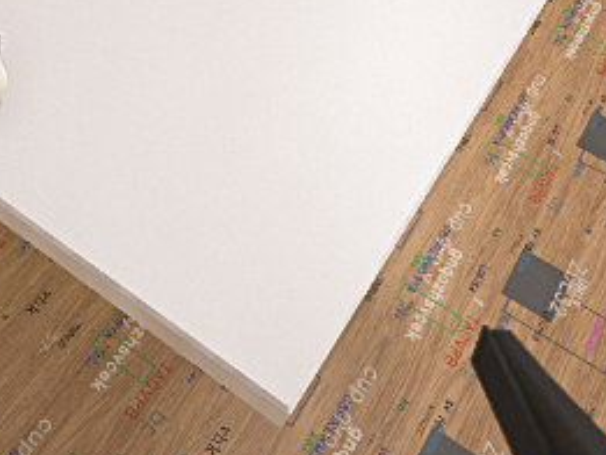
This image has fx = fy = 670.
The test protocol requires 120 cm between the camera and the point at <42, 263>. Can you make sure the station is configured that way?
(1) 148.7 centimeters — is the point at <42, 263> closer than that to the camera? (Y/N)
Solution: Y
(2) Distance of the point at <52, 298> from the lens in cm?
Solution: 103.7 centimeters
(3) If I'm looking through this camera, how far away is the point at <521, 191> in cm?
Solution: 126.7 centimeters
